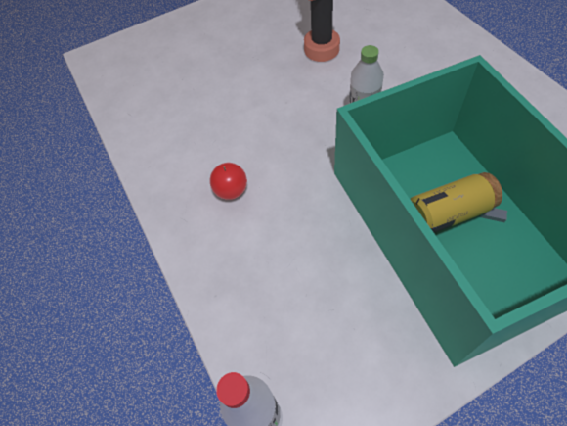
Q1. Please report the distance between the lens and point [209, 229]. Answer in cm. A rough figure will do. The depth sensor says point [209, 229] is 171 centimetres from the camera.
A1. 171

